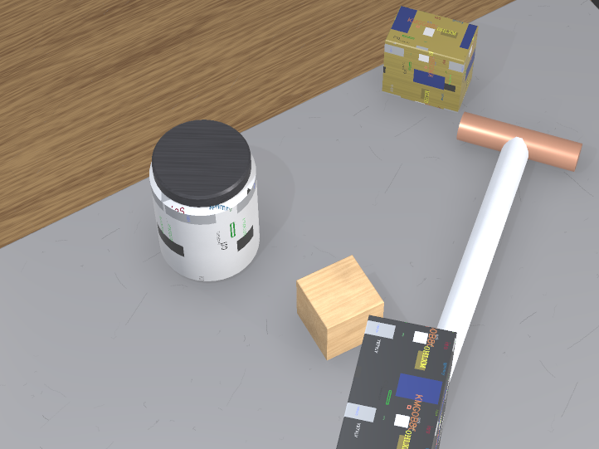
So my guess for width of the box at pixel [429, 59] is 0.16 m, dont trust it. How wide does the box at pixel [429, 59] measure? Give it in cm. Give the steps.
Distance from the camera ≈ 137.6 cm
Edge pixels: (385, 47), (472, 70)
Size in pixels = √((472 - 385)² + (70 - 47)²) = 90 px
Focal length ≈ 1510 px
Real size = distance from the camera · size in pixels / focal length = 137.6 · 90 / 1510 = 8.2 cm
